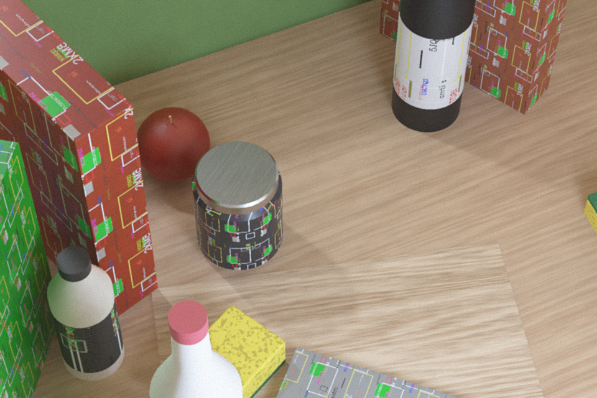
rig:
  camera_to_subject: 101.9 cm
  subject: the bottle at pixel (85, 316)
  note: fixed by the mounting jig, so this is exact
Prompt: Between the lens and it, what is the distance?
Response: 101.9 cm

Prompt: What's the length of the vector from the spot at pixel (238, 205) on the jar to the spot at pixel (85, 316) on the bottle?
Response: Approx. 14.2 cm

